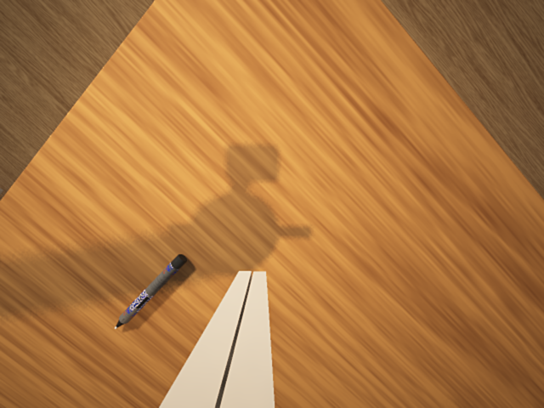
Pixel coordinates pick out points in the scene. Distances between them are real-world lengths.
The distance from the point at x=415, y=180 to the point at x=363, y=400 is 25 centimetres.
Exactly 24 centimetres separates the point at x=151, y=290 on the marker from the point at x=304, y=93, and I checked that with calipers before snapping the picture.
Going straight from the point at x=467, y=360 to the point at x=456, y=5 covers 144 centimetres.
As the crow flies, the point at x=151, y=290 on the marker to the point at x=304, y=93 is 24 centimetres.
